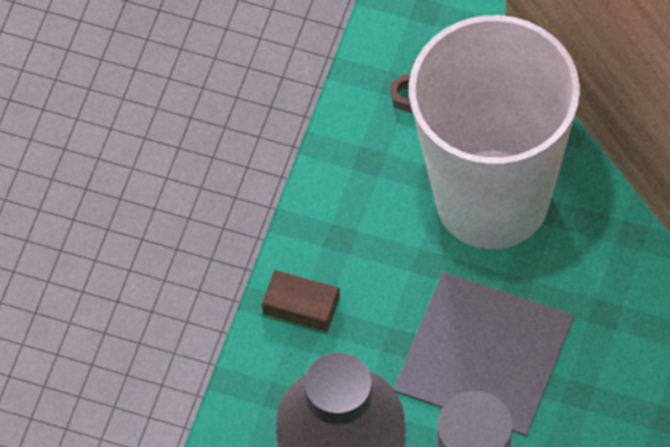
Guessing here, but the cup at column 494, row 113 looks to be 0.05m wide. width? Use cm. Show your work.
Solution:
Depth ~ 187.9 cm
Opposite edges: (423, 149), (574, 111)
Apparent size = sqrt((574 - 423)**2 + (149 - 111)**2) = 156 px
Focal length ~ 3960 px
Physical size = depth * apparent size / focal length = 187.9 * 156 / 3960 = 7.4 cm
